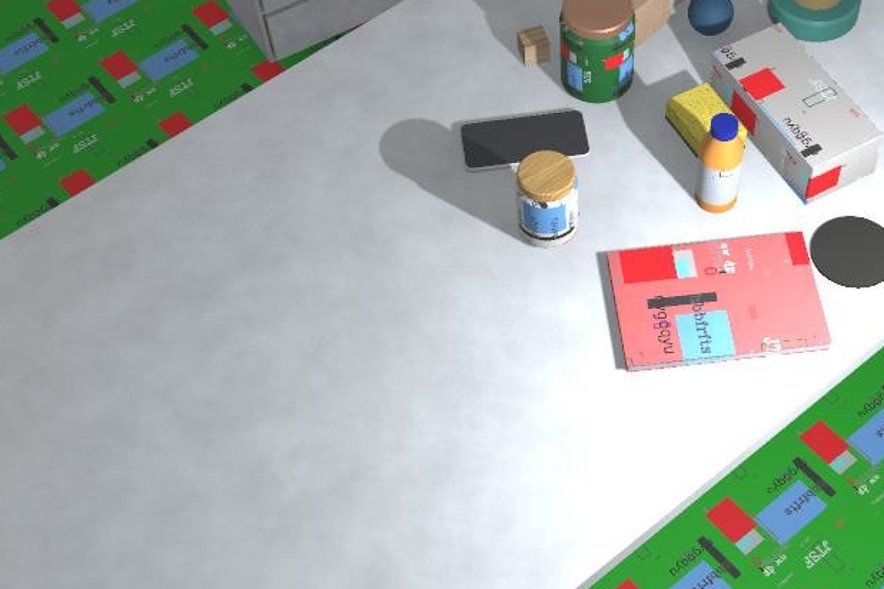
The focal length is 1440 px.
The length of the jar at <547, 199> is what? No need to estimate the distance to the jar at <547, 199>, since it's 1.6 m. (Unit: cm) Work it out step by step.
Depth ~ 160.0 cm, as given
Edges: (546, 150), (546, 246)
Span in the image = 246 - 150 = 96 px
Actual span = depth * span in the image / focal length = 160.0 * 96 / 1440 = 10.7 cm
